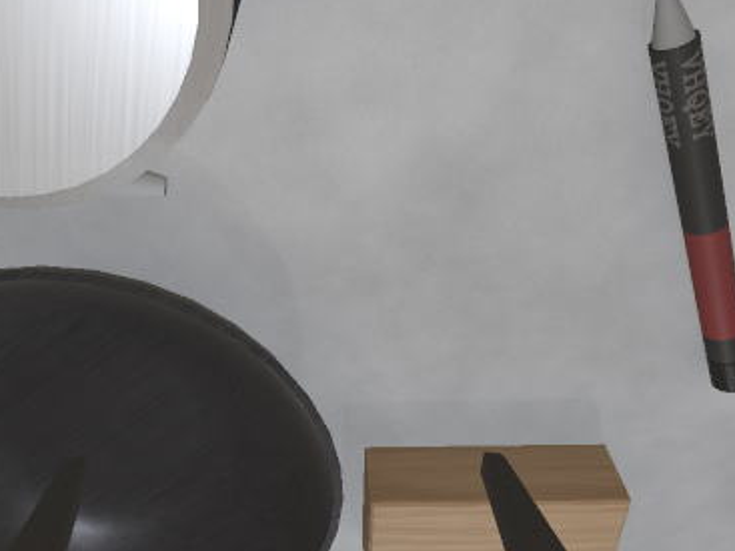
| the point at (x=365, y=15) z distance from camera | 0.216 m. |
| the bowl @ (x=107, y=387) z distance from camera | 0.271 m. |
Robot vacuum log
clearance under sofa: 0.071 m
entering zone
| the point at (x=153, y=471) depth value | 0.294 m. |
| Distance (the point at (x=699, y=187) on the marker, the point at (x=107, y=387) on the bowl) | 0.204 m. |
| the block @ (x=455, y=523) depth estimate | 0.282 m. |
